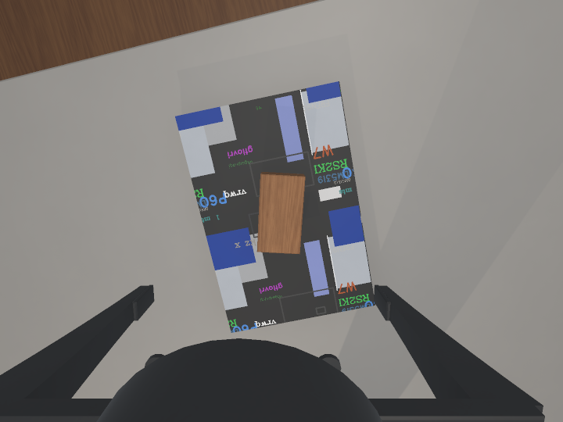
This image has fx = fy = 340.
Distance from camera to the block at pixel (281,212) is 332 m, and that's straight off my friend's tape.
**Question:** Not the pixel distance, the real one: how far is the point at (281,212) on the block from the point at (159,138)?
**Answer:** Around 153 mm

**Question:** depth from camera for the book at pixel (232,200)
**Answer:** Around 355 mm

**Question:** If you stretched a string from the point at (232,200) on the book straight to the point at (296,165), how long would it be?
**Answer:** Around 76 mm

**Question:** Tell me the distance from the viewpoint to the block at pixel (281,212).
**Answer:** 332 m can't be right. It looks like about 332 mm.

